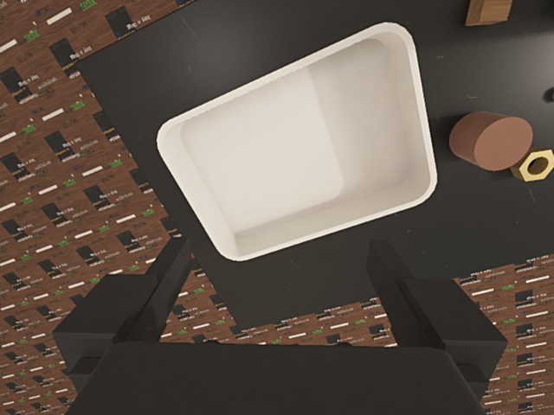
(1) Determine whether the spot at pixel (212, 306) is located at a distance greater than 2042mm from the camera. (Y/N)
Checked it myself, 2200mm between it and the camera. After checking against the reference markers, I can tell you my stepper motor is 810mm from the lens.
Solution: Y
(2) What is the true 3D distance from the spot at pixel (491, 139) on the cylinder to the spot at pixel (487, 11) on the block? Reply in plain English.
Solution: Taking depth into account, the spot at pixel (491, 139) on the cylinder and the spot at pixel (487, 11) on the block are 170mm apart.
